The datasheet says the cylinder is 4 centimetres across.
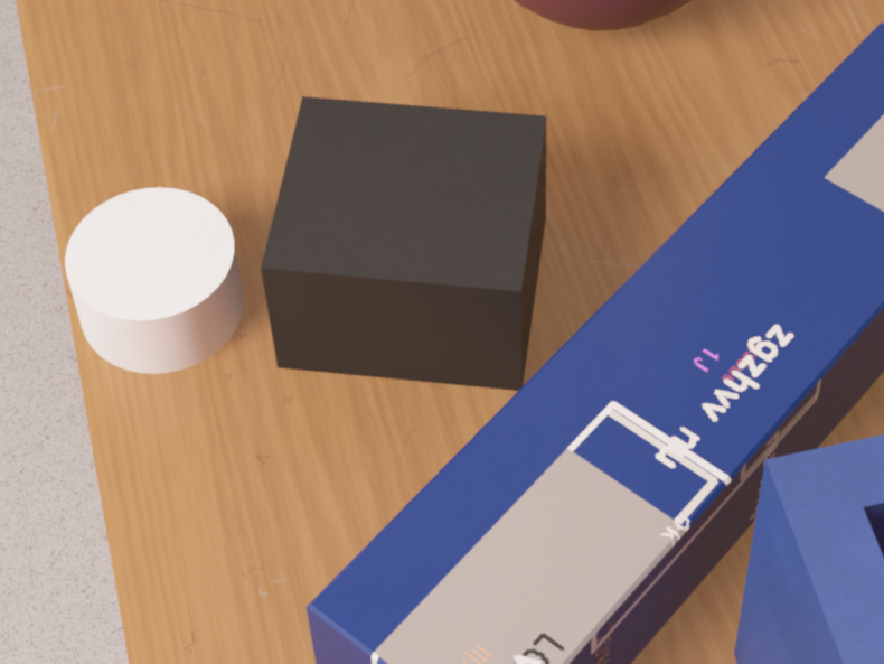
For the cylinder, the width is 4 centimetres.
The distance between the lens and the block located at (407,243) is 49 centimetres.
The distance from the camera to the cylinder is 50 centimetres.
